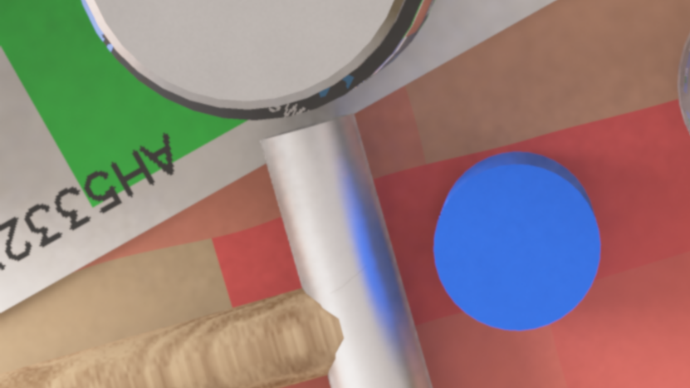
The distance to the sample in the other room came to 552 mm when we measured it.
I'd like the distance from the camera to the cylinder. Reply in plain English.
The distance between the lens and the cylinder is 833 mm.
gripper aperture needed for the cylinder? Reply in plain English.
The width of the cylinder is 43 mm.
